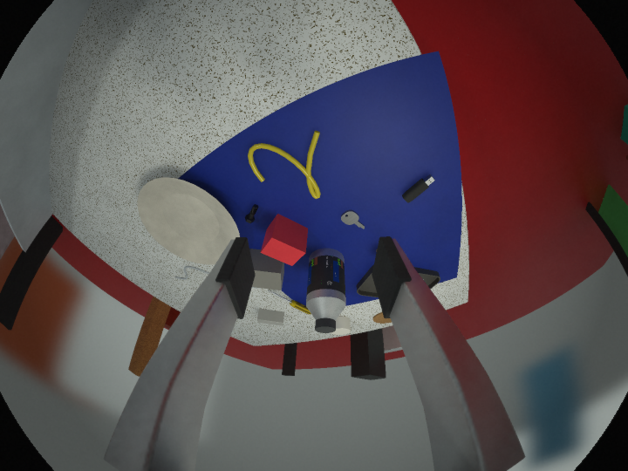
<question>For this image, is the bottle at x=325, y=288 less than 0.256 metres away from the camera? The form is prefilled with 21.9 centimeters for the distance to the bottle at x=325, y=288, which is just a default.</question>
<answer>No.</answer>
